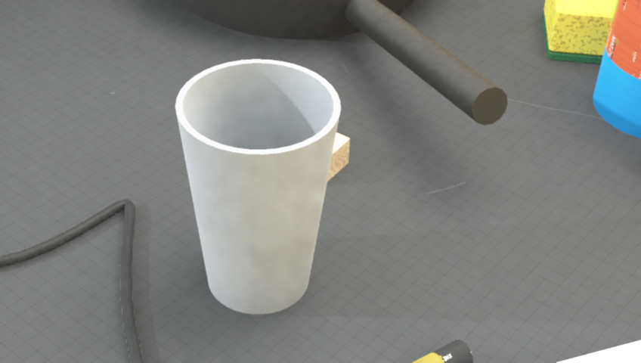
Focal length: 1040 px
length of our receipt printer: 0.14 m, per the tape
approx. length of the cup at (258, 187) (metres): 0.124
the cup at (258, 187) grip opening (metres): 0.064
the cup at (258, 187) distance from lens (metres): 0.458
